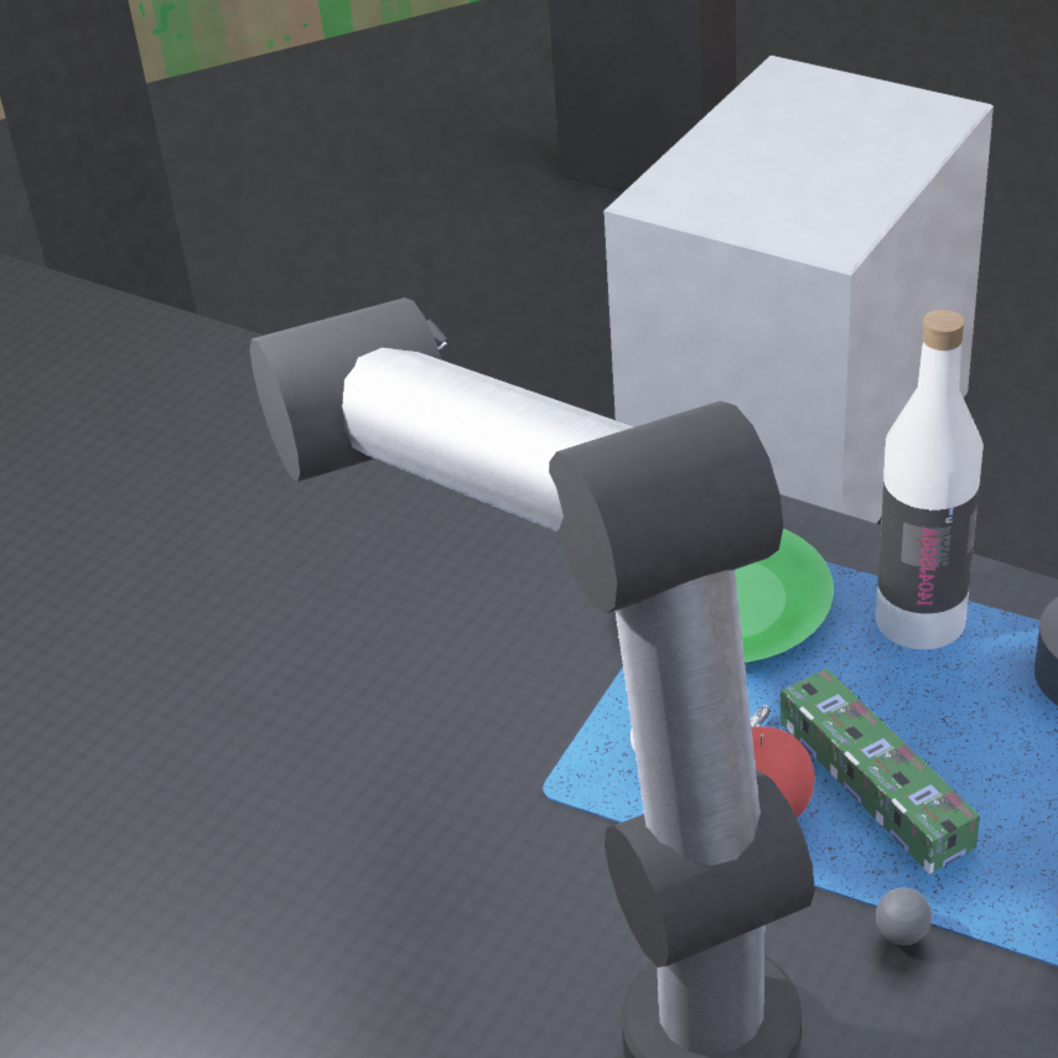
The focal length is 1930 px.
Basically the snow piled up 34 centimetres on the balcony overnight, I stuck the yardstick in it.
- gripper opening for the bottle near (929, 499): 7 centimetres
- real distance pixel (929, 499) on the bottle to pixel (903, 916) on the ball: 33 centimetres
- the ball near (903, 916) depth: 134 centimetres
